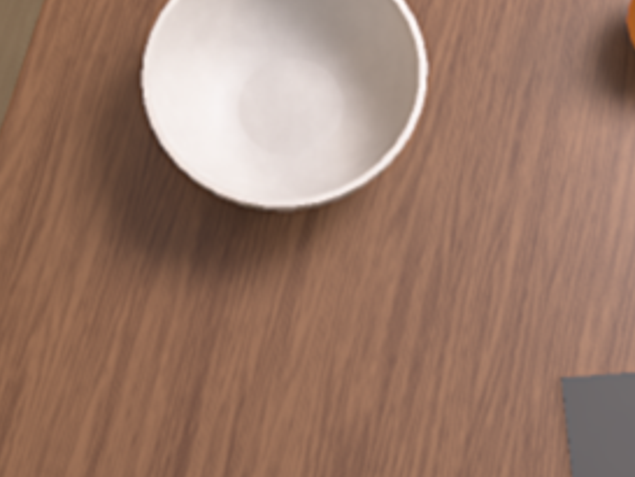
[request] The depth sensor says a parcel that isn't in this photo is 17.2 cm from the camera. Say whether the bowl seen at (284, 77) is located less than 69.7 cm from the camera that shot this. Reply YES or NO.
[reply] NO
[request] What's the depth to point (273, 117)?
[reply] 81.7 cm
